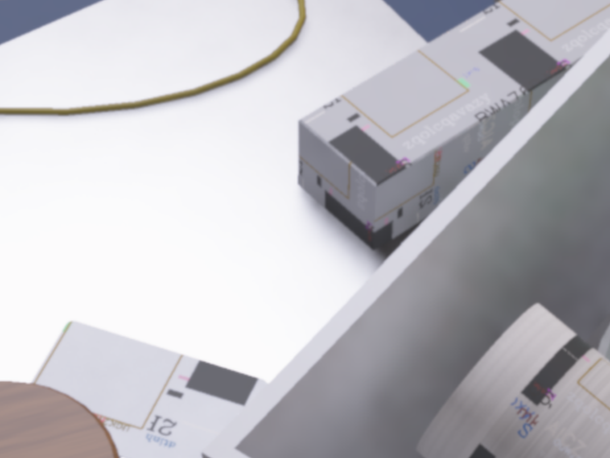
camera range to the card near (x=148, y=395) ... 87 cm.
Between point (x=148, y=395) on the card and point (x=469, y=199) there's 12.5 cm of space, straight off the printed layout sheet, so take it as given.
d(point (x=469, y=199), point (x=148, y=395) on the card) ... 12.5 cm.
